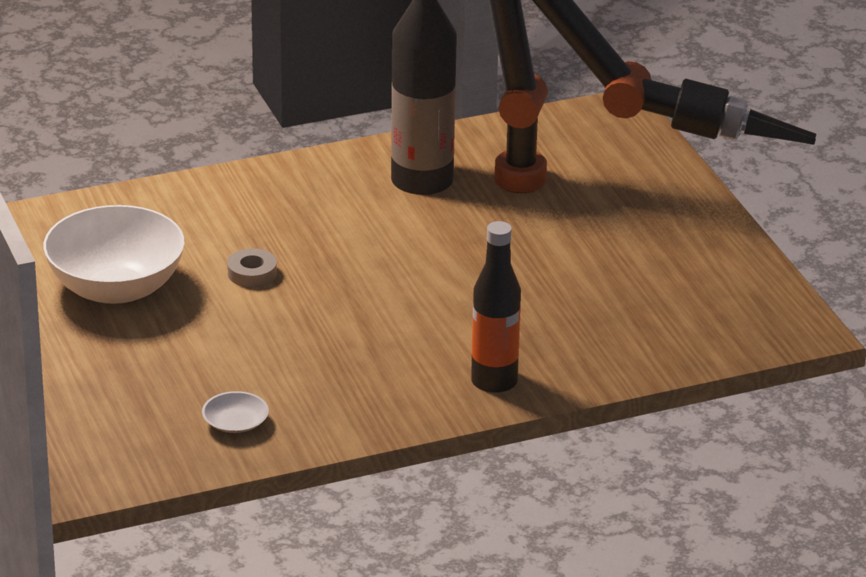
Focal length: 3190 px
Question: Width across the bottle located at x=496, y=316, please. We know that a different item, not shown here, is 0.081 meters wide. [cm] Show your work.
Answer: Depth ~ 400.2 cm
Opposite edges: (473, 306), (520, 307)
Span in the image = sqrt((520 - 473)**2 + (307 - 306)**2) = 47 px
Real span = depth * span in the image / focal length = 400.2 * 47 / 3190 = 5.9 cm
